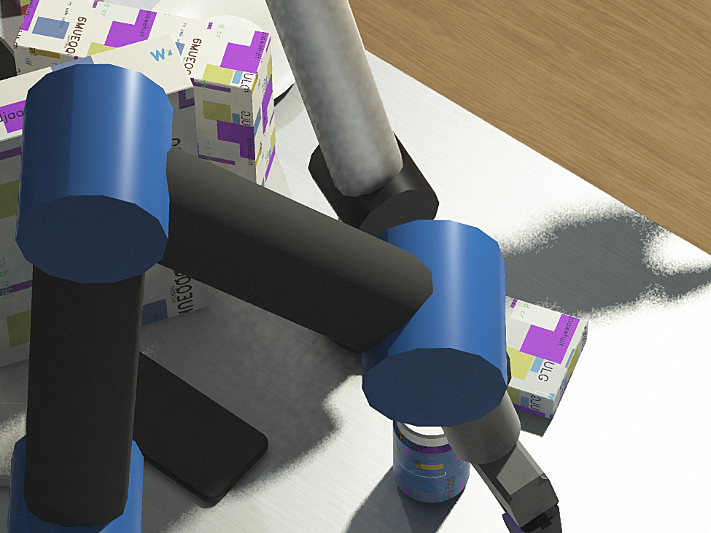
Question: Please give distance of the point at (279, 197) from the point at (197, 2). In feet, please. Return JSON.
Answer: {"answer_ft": 2.6}

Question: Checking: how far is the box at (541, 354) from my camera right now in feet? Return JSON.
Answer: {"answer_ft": 10.9}

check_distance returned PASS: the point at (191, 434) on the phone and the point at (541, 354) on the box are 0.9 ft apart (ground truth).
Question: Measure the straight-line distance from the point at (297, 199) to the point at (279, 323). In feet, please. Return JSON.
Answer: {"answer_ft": 0.4}

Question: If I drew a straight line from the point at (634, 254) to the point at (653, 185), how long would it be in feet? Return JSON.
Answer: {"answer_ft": 2.5}

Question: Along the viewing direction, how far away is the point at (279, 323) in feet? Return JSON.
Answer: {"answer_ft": 10.5}

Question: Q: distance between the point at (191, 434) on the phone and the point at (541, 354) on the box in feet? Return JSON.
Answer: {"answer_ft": 0.9}

